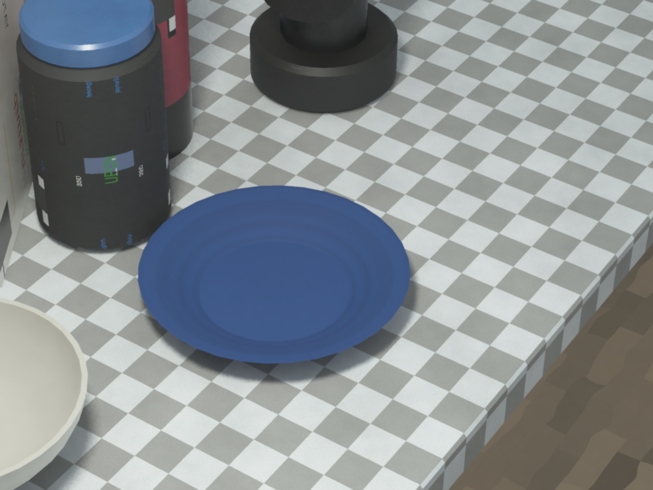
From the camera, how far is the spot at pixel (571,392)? 226.5 centimetres, roughly.
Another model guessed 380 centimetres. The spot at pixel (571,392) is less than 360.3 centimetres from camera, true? yes
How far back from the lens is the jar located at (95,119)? Roughly 95 centimetres.
